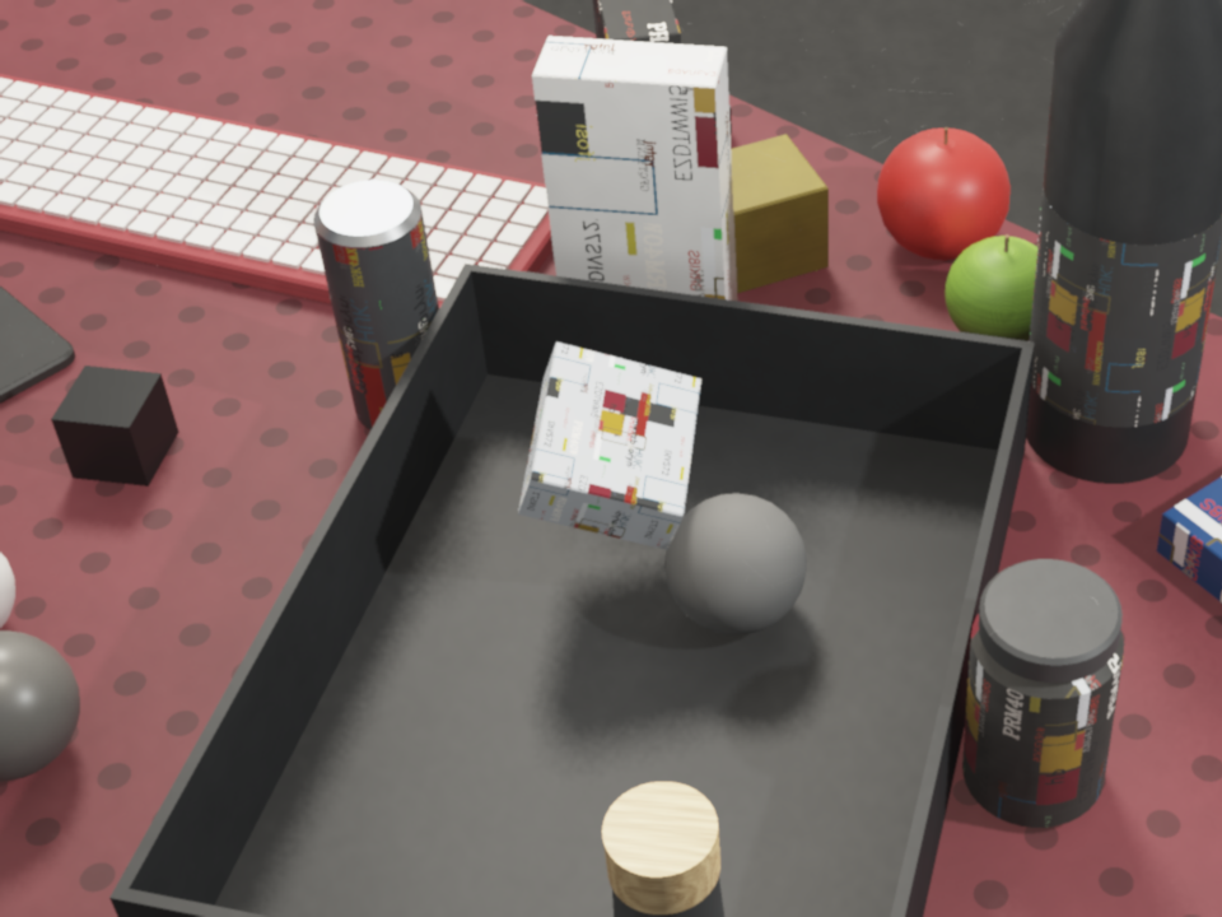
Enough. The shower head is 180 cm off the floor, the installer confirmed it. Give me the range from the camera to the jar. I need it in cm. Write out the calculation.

Real size ≈ 6.1 cm
Endpoints: (968, 686), (1115, 700)
Apparent size = √((1115 - 968)² + (700 - 686)²) = 148 px
Focal length ≈ 2030 px
Depth = focal length × real size / apparent size = 2030 × 6.1 / 148 = 83.7 cm
